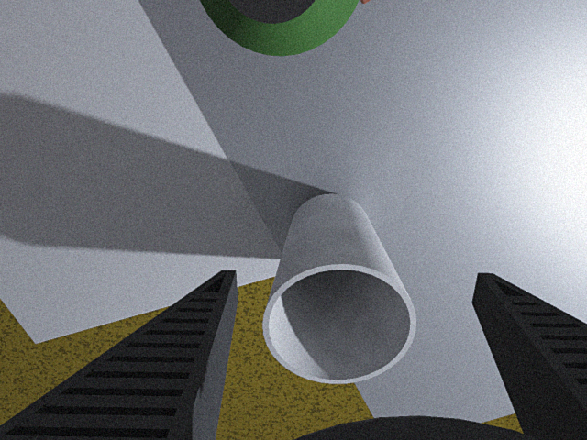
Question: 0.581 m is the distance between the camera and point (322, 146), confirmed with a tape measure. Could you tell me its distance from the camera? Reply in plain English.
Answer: The range from the camera to point (322, 146) is 0.581 m.

